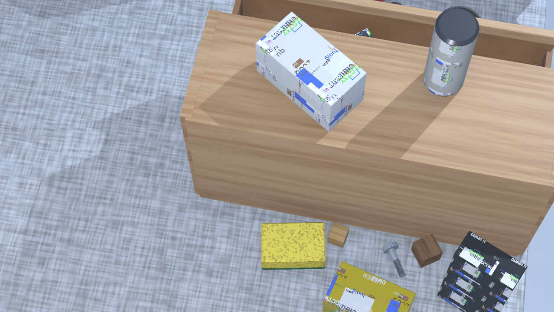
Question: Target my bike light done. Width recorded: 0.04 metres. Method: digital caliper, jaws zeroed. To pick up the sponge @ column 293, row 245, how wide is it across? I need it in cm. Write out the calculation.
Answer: Distance ≈ 152.6 cm
Edge pixels: (261, 246), (324, 245)
Size in pixels = √((324 − 261)² + (246 − 245)²) = 63 px
Focal length ≈ 1060 px
Actual size = distance × size in pixels ÷ focal length = 152.6 × 63 ÷ 1060 = 9.1 cm
